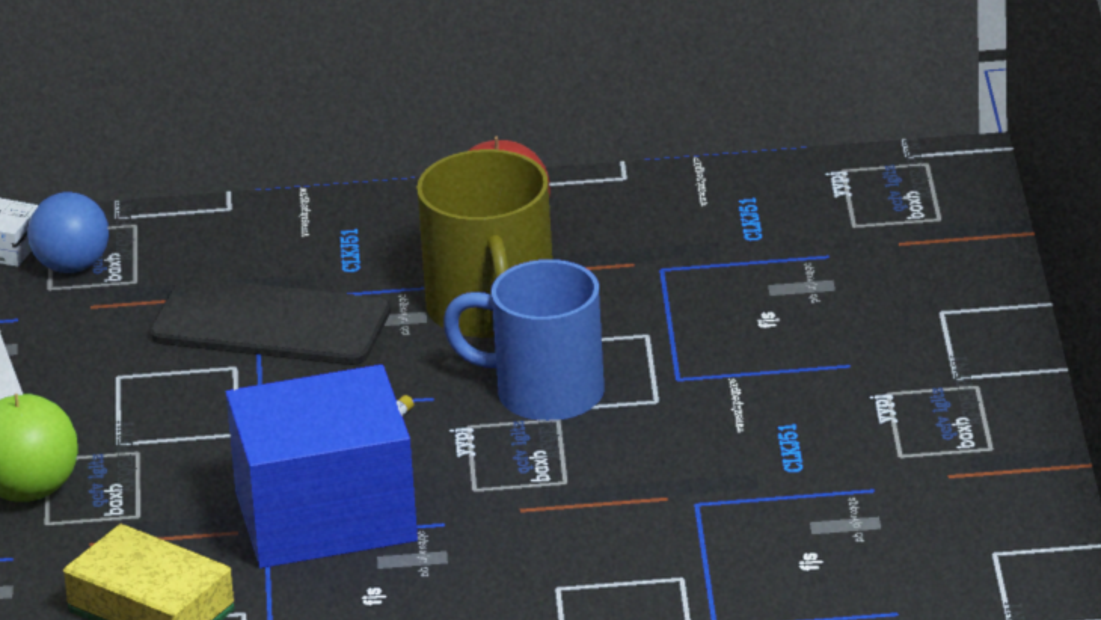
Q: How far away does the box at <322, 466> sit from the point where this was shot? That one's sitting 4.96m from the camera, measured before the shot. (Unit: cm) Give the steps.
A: Depth: about 496.0 cm, as given
There's nothing to calculate: the depth is 496.0 cm.
